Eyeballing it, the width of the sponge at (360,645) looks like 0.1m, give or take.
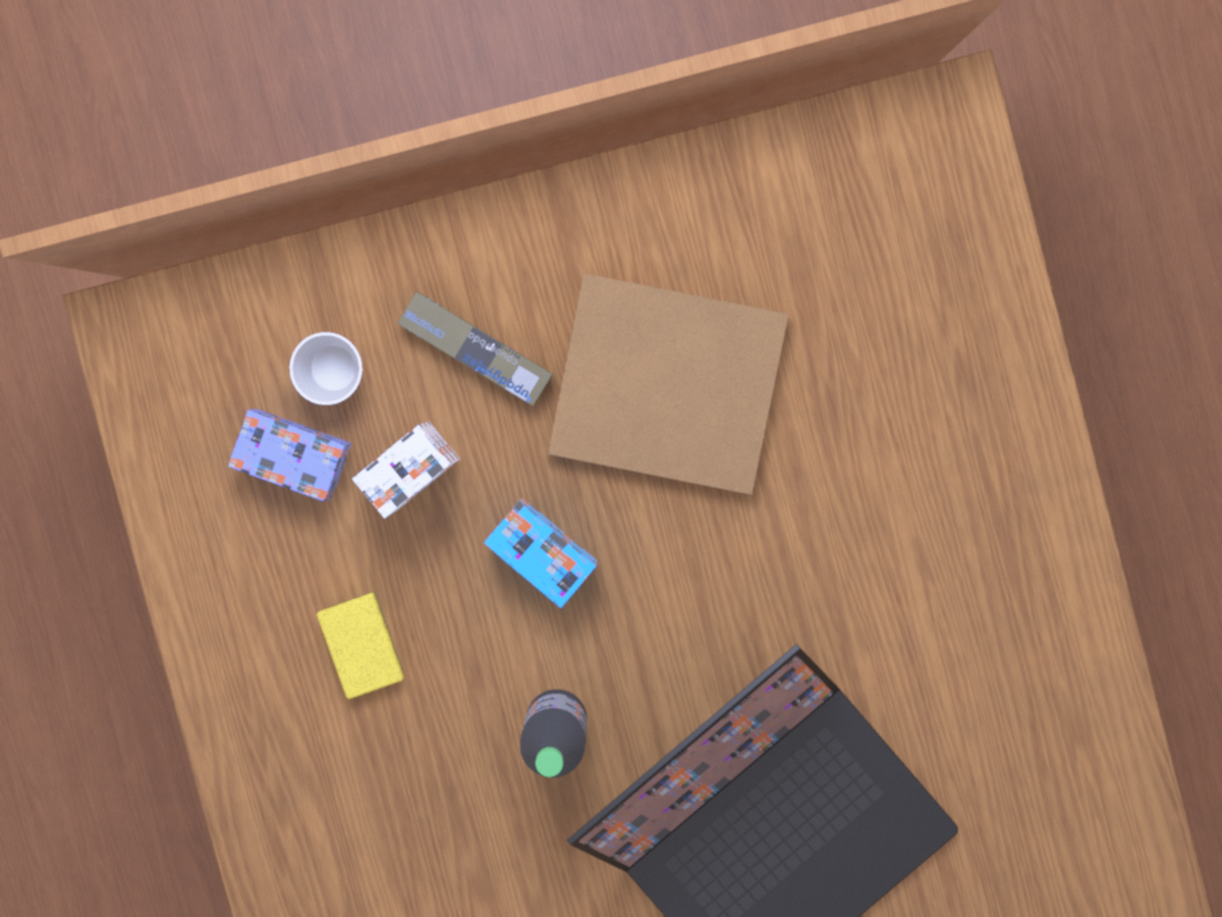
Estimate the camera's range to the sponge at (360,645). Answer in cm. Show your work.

True span ≈ 7.4 cm
Edge pixels: (332, 655), (389, 635)
Span in the image = √((389 - 332)² + (655 - 635)²) = 60 px
Focal length ≈ 2210 px
Distance from the camera = focal length · true span / span in the image = 2210 · 7.4 / 60 = 272.6 cm
